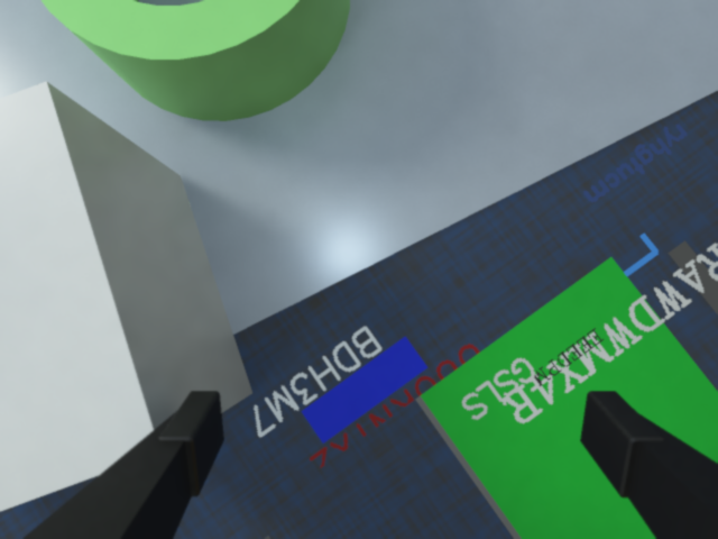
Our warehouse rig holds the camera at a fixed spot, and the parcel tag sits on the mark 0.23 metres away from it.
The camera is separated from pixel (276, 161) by 0.19 metres.
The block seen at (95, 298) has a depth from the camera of 0.11 metres.
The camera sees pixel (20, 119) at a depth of 0.12 metres.
